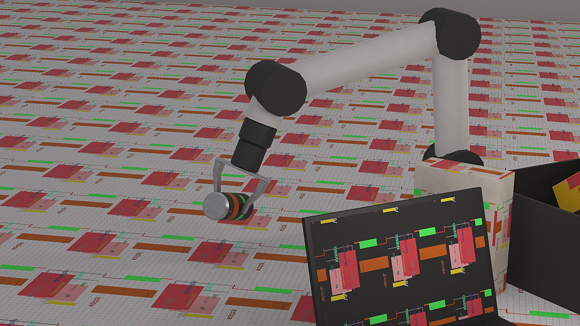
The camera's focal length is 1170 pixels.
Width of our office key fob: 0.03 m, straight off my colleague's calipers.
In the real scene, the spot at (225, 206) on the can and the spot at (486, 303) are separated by 0.51 m, point to point.
